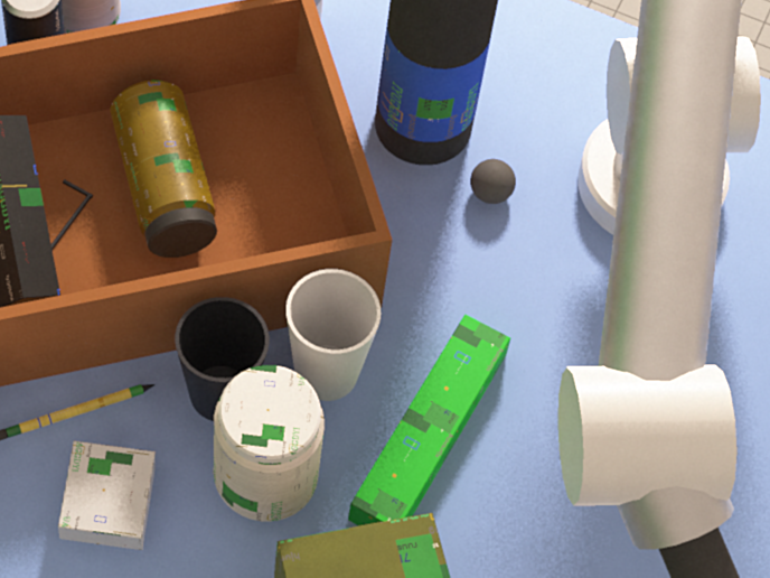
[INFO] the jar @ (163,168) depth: 6 ft
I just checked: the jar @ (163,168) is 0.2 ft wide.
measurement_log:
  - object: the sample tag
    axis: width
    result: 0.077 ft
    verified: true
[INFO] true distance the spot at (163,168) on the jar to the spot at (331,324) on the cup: 0.6 ft
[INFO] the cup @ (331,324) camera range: 5.5 ft
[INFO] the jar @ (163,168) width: 0.2 ft
